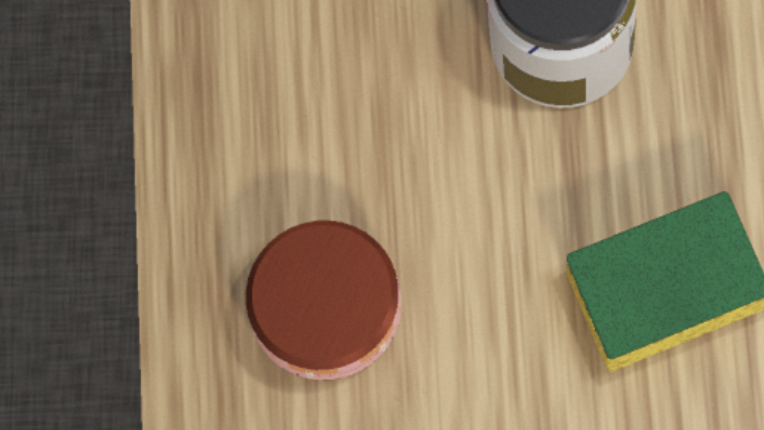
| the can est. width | 0.08 m. |
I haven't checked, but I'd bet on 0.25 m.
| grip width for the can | 0.08 m. |
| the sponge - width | 0.07 m. |
